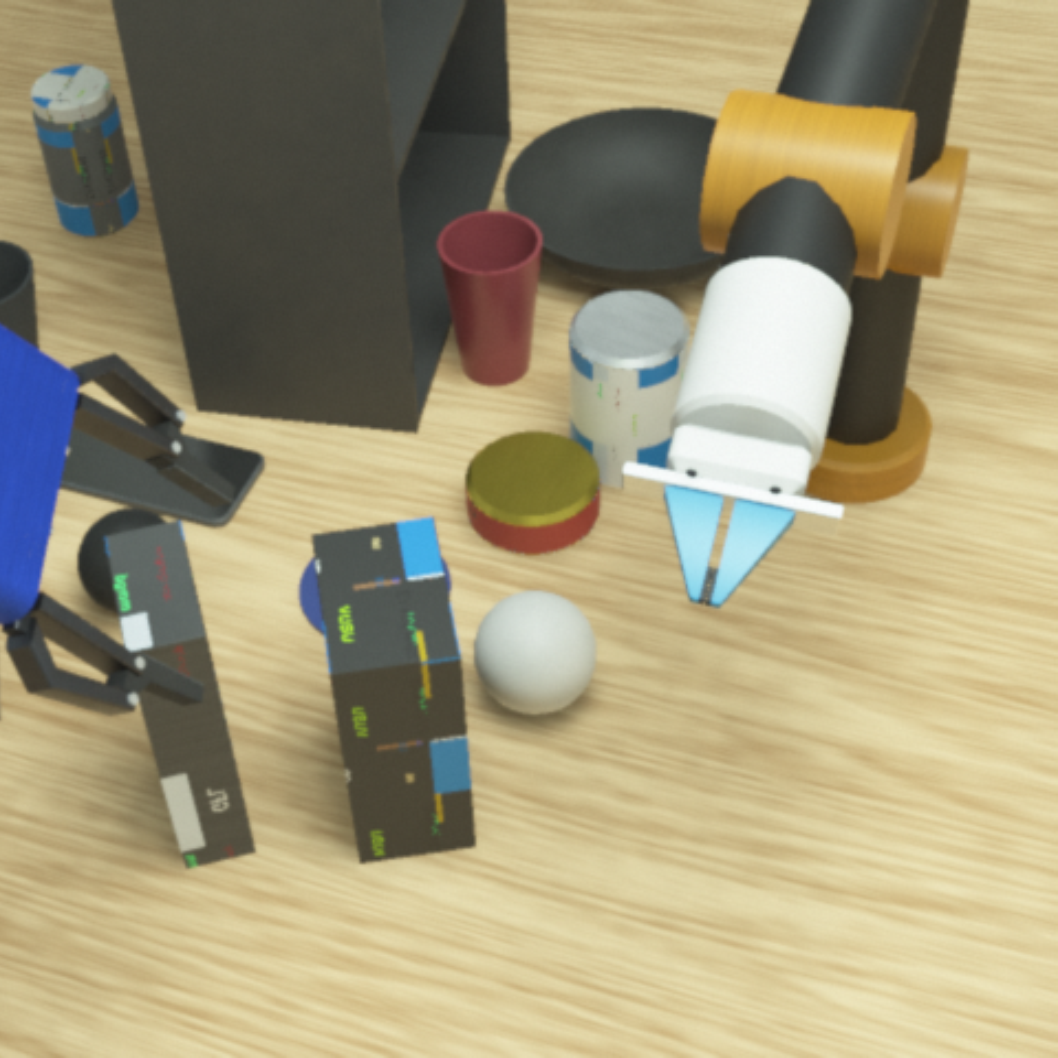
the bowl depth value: 1394 mm.
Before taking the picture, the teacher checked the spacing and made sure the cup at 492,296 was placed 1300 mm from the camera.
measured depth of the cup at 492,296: 1300 mm.
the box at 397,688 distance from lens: 977 mm.
